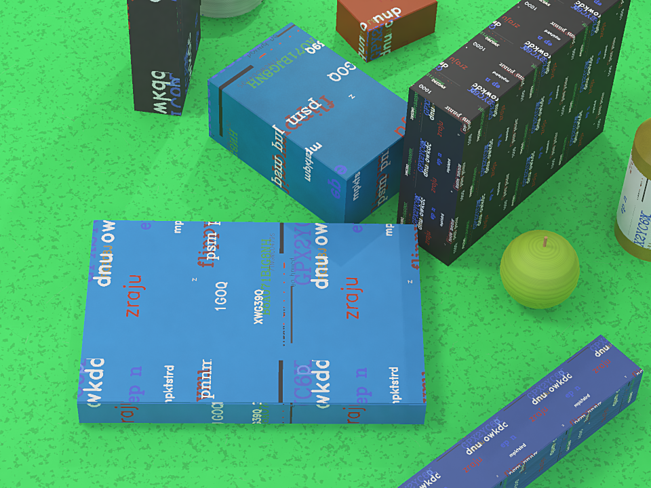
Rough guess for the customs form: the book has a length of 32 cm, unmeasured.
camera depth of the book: 137 cm
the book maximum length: 25 cm
